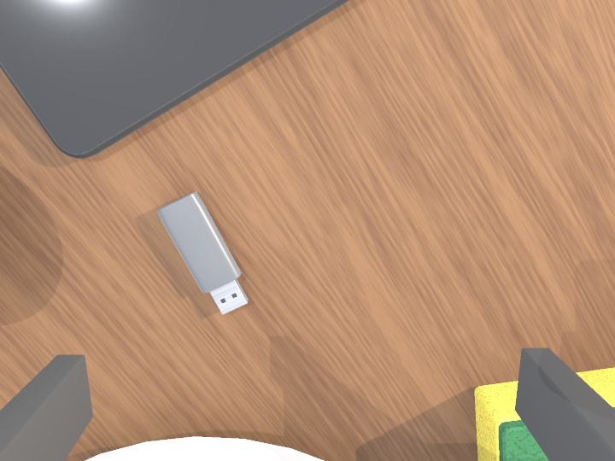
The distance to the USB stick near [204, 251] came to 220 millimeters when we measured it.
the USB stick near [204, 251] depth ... 220 millimeters
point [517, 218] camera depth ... 230 millimeters
